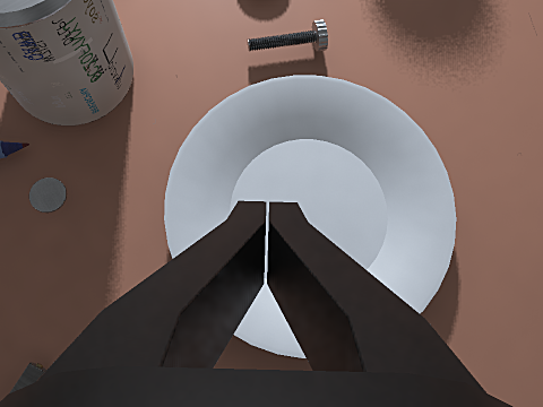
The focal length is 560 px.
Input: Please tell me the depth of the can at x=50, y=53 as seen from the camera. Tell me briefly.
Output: About 25.9 centimetres from the camera.
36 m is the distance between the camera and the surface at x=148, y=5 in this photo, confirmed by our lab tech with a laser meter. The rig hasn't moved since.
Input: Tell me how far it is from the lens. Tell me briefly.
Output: Roughly 36.2 centimetres. The 36 m figure must have the wrong number or unit.
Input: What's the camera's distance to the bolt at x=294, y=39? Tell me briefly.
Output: I'd estimate 34.7 centimetres.
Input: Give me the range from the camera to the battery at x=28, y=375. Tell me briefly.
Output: Roughly 28.6 centimetres.
